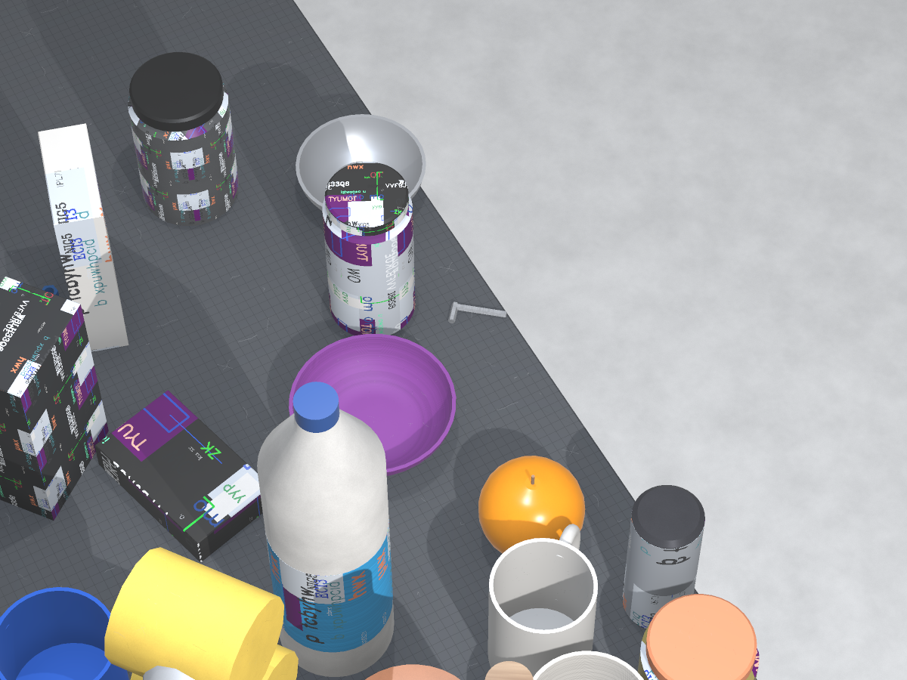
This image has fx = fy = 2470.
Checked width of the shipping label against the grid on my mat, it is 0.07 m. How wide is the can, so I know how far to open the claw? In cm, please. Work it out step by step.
Distance from the camera ≈ 179.4 cm
Endpoints: (627, 553), (697, 561)
Size in pixels = √((697 − 627)² + (561 − 553)²) = 70 px
Real size = distance from the camera × size in pixels ÷ focal length = 179.4 × 70 ÷ 2470 = 5.1 cm
